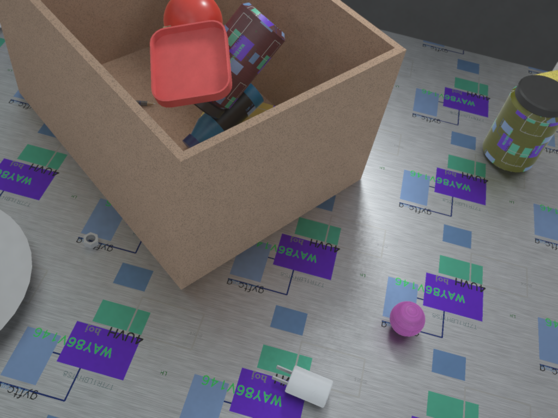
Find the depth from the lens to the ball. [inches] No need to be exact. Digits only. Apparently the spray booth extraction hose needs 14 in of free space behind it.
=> 26
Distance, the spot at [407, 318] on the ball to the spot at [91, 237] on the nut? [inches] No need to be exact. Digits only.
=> 15
